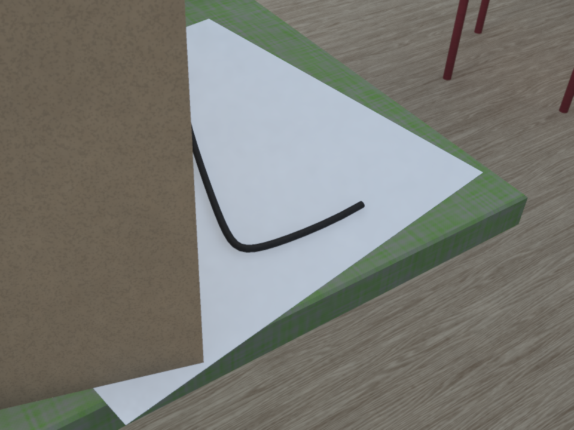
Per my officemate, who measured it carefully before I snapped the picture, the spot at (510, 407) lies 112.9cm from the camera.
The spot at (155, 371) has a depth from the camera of 30.3cm.
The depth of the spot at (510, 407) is 112.9cm.
